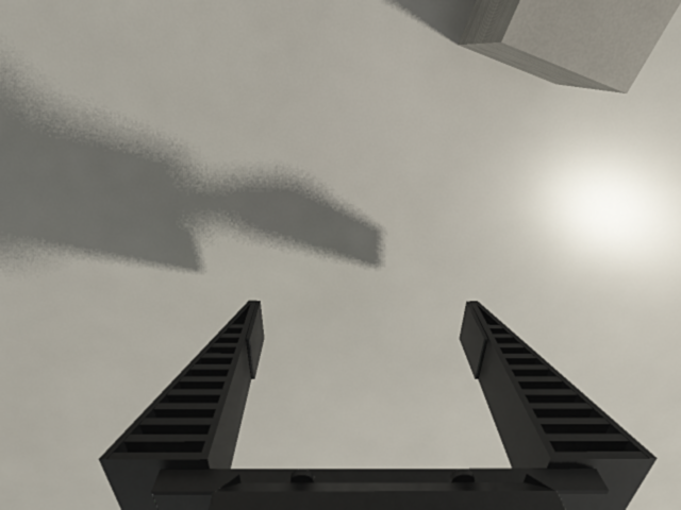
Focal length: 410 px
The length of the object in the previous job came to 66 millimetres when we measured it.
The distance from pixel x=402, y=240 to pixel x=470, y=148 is 46 millimetres.
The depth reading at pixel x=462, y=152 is 162 millimetres.
